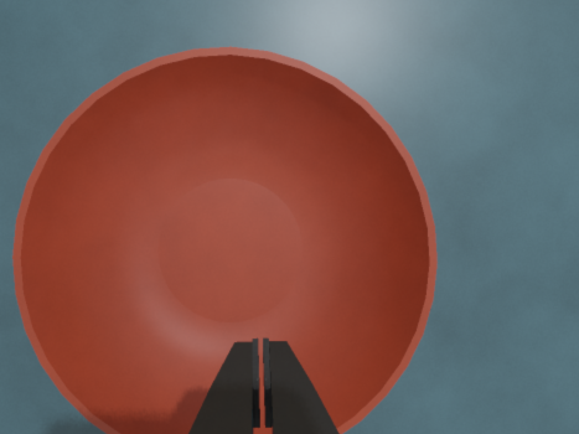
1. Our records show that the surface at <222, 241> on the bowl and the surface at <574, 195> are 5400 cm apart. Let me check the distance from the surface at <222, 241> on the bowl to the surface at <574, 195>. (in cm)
Roughly 17.3 cm. The 5400 cm figure must have the wrong number or unit.
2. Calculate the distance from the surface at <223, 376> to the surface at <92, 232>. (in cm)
12.9 cm
